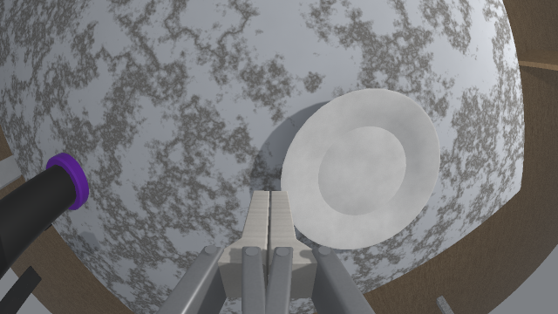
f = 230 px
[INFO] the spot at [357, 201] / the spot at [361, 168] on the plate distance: 4.5 centimeters
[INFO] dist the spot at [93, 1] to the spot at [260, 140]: 28.9 centimeters
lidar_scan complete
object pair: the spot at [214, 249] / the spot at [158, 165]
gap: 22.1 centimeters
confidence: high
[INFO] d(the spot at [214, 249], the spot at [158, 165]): 22.1 centimeters
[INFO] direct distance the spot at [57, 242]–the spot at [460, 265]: 351 centimeters
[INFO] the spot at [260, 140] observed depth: 25.5 centimeters
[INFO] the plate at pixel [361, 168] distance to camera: 26.7 centimeters
